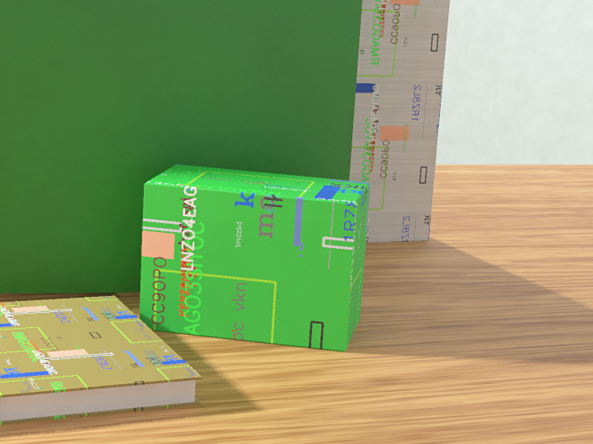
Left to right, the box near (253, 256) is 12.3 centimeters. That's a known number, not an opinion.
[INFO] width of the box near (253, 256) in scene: 12.3 centimeters
